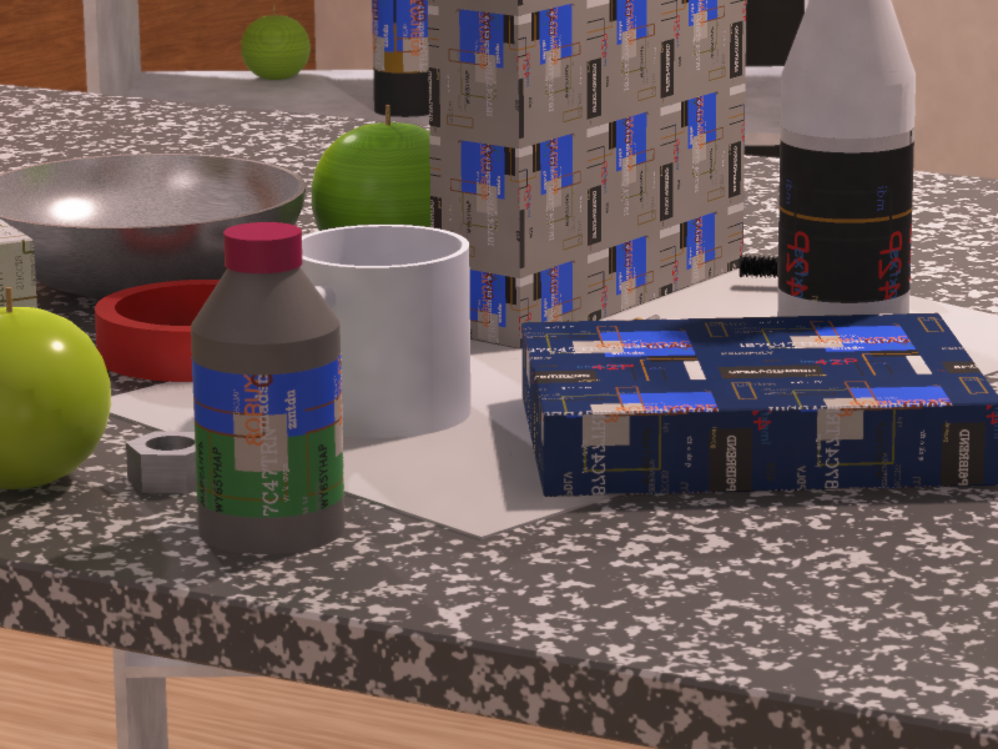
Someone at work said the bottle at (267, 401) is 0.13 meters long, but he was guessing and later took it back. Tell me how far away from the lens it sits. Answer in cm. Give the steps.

Real size ≈ 12.8 cm
Endpoints: (262, 222), (272, 553)
Apparent size = √((272 - 262)² + (553 - 222)²) = 331 px
Focal length ≈ 3170 px
Distance from the camera = focal length · real size / apparent size = 3170 · 12.8 / 331 = 122.6 cm
